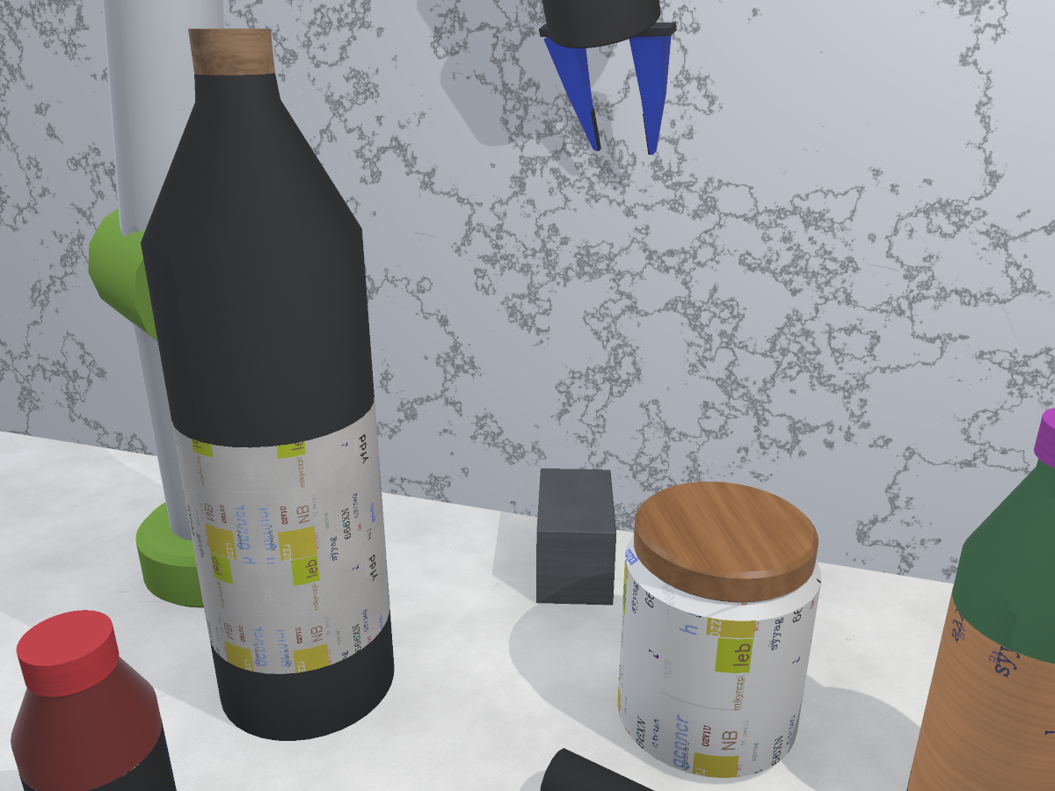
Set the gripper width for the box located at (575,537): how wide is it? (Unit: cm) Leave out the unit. 4.5
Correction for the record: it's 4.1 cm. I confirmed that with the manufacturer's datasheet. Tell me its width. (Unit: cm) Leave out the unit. 4.1
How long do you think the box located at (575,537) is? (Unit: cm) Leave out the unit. 7.9
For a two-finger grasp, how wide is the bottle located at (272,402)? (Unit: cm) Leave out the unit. 7.7
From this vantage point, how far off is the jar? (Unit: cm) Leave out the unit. 32.7
